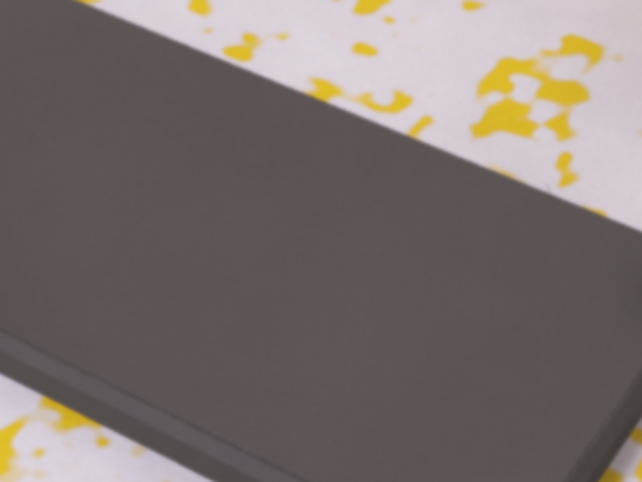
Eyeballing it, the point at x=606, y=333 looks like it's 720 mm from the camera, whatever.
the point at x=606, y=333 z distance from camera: 277 mm
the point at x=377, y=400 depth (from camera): 267 mm
